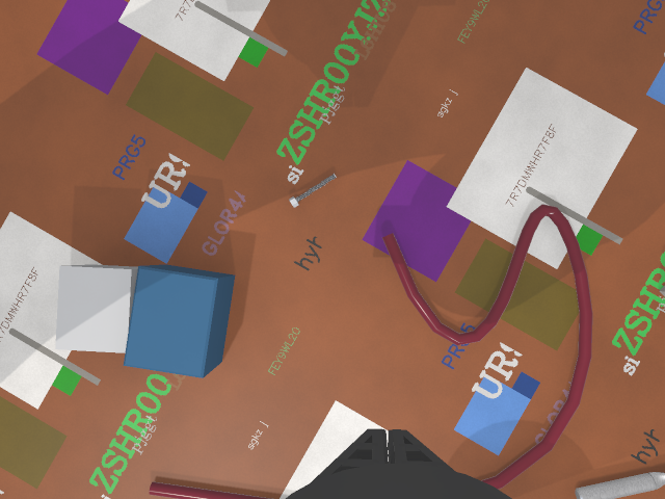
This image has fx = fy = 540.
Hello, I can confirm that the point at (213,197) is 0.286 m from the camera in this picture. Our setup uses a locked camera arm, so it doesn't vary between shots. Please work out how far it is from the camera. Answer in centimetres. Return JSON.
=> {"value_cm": 28.6}
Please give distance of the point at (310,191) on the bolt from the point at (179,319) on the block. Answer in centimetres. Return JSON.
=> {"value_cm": 9.2}
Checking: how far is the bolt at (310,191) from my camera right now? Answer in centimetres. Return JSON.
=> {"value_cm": 28.1}
